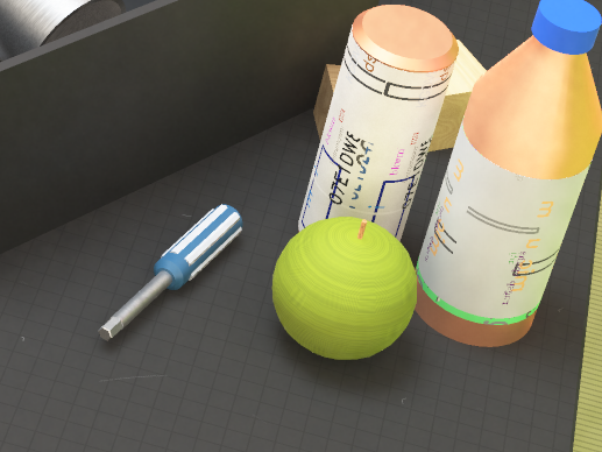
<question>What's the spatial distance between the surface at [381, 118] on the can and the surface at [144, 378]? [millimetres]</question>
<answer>roughly 169 mm</answer>
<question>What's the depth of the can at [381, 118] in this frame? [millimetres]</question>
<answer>roughly 1129 mm</answer>
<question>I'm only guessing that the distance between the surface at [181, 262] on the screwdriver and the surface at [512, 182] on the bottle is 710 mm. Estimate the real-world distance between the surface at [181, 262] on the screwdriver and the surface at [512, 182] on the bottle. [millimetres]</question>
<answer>roughly 168 mm</answer>
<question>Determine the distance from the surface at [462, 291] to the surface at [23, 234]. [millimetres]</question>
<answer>roughly 218 mm</answer>
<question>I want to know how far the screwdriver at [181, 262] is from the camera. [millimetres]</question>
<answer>roughly 1143 mm</answer>
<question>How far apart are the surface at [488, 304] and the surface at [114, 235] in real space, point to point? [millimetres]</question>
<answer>roughly 190 mm</answer>
